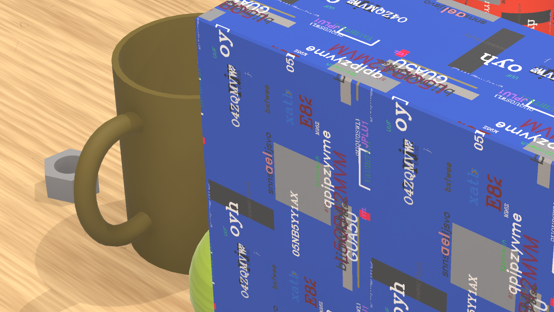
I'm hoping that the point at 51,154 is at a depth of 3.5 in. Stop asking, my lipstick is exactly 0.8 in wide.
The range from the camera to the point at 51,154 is 33.7 in.
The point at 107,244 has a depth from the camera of 29.4 in.
